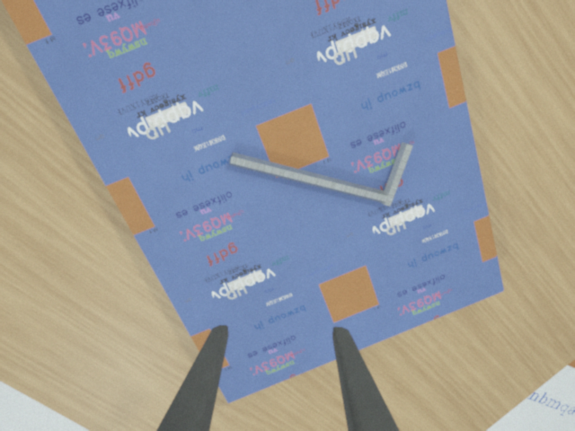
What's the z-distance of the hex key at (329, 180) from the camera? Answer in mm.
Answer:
around 192 millimeters
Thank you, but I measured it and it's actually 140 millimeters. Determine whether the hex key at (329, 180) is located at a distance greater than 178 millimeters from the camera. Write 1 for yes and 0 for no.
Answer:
0
